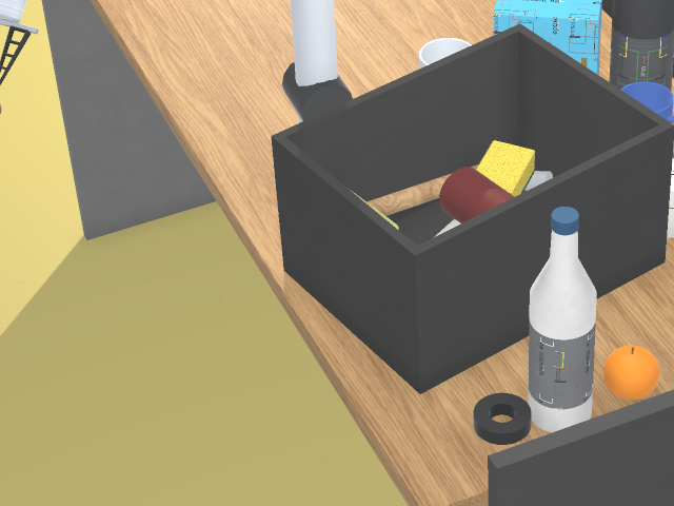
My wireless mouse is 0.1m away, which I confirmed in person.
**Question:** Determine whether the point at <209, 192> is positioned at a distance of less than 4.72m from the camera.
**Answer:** Yes

